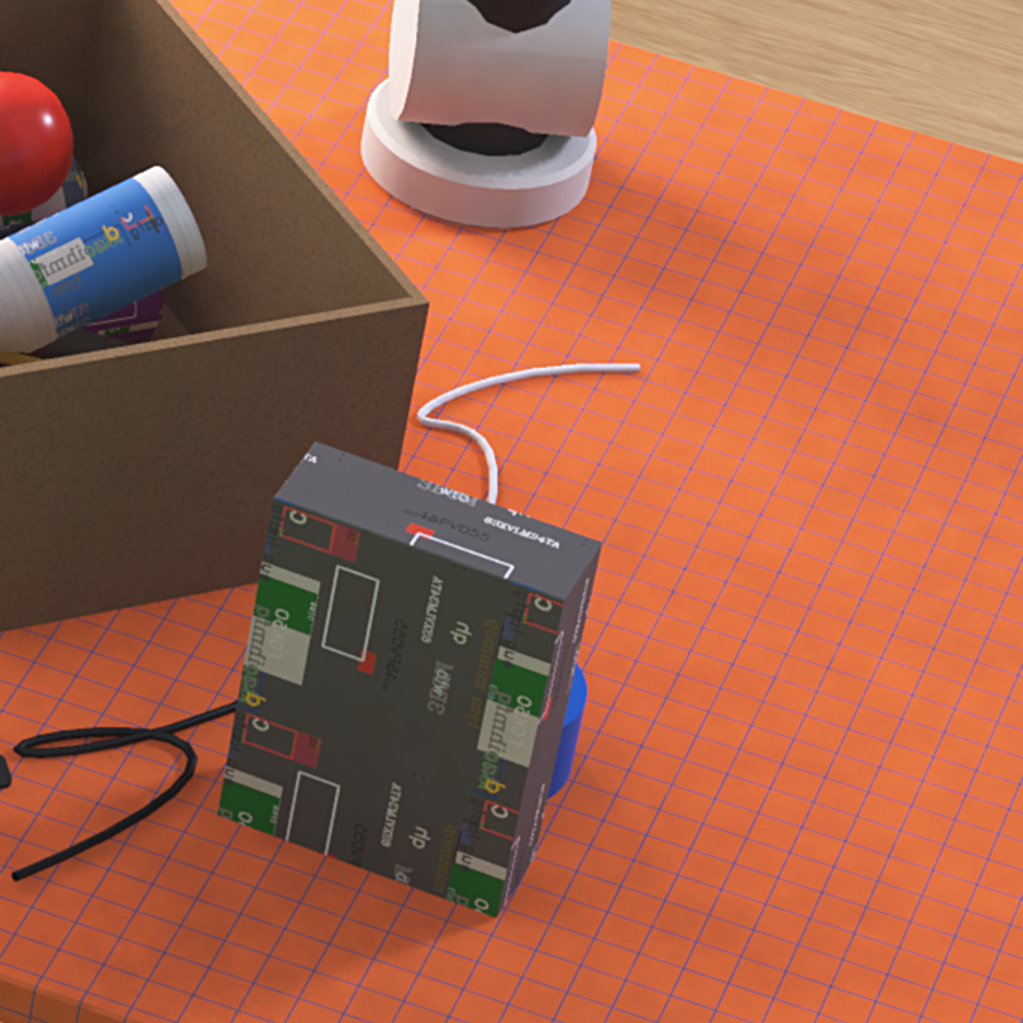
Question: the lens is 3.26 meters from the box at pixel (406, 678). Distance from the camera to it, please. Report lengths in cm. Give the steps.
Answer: Depth = 326.0 cm (from the question)
There's nothing to calculate: the depth is 326.0 cm.
